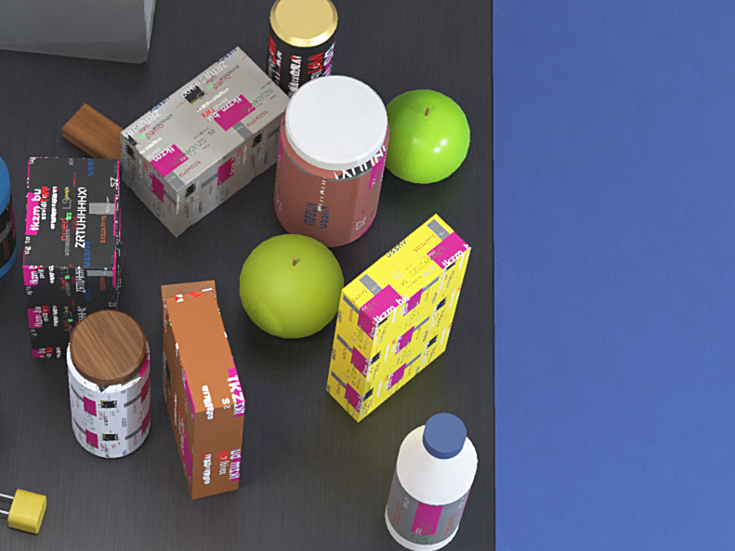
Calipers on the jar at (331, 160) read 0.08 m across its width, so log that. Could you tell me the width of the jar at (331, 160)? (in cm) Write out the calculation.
Actual size = 8.0 cm (as stated)
Answer: 8.0 cm
